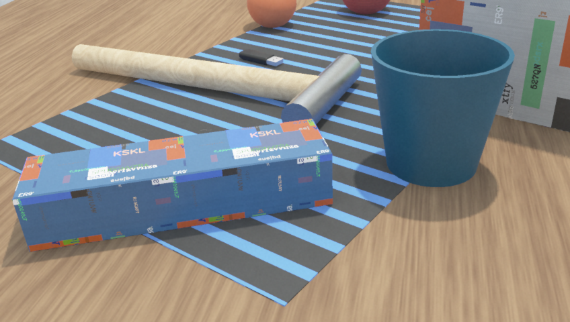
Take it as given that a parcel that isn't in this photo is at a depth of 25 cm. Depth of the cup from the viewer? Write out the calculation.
Real size ≈ 7.1 cm
Endpoints: (379, 108), (497, 108)
Size in the image = 497 - 379 = 118 px
Focal length ≈ 600 px
Depth = focal length · real size / size in the image = 600 · 7.1 / 118 = 36.1 cm
